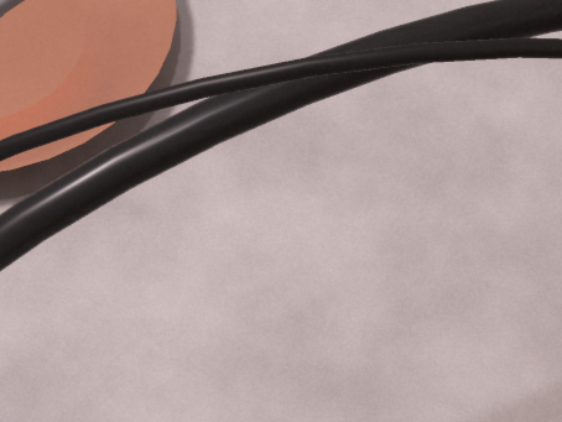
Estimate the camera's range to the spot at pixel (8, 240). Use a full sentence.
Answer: The camera depth at the spot at pixel (8, 240) is 36.8 cm.
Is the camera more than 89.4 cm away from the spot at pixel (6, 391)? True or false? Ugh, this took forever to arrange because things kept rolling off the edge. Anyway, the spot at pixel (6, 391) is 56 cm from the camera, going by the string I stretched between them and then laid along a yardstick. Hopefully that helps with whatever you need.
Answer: false
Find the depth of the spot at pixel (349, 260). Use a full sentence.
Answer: Seen from the camera, the spot at pixel (349, 260) lies at a depth of 59.9 cm.
